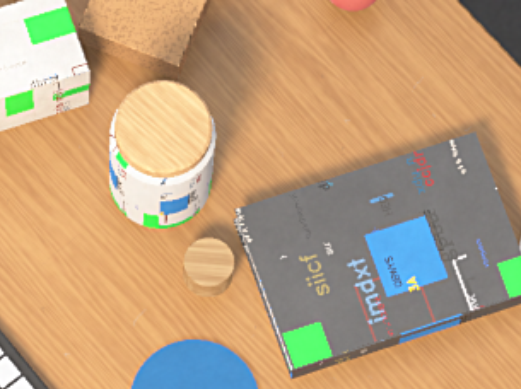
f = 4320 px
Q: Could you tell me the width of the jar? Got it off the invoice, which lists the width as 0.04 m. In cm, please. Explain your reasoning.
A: Real size = 4.0 cm (given)
No estimate is needed, so the answer is 4.0 cm.
